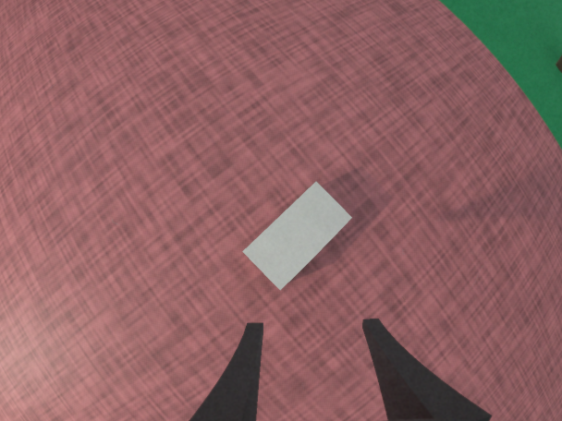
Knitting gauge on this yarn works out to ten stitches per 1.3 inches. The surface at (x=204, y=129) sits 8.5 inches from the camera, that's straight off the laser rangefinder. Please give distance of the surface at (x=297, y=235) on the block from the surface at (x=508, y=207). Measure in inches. roughly 7.9 inches
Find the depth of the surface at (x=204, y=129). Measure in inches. 8.5 inches
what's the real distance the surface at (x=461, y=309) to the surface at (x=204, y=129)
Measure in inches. roughly 9.5 inches
